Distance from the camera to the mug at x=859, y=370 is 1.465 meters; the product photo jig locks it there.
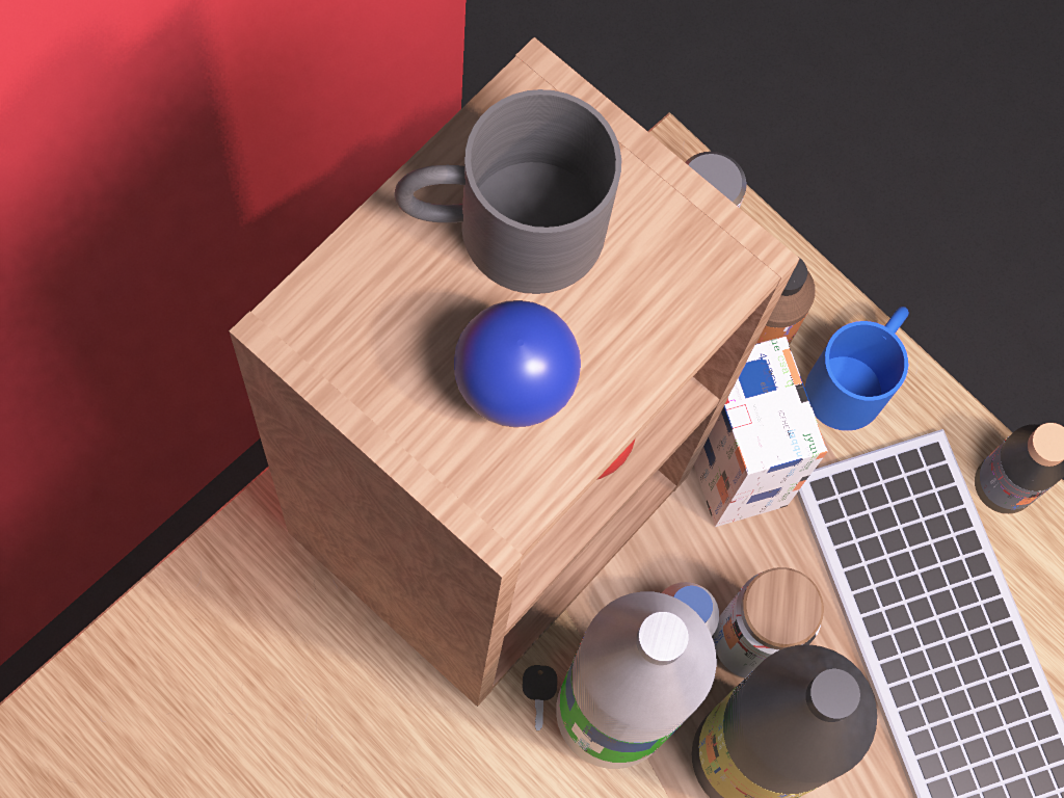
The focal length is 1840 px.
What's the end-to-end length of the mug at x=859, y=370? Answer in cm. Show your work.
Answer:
Distance from the camera = 146.5 cm (given)
Edge pixels: (826, 425), (899, 308)
Size in pixels = √((899 − 826)² + (425 − 308)²) = 138 px
Actual size = distance from the camera × size in pixels ÷ focal length = 146.5 × 138 ÷ 1840 = 11.0 cm
